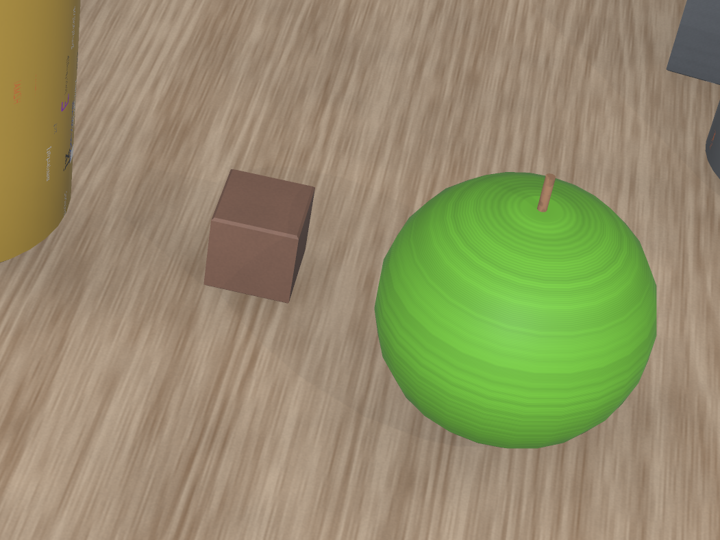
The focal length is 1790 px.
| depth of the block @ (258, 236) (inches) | 19 |
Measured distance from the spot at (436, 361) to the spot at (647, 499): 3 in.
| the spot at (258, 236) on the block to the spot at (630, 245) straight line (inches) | 4 |
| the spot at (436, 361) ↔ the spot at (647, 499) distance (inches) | 3 |
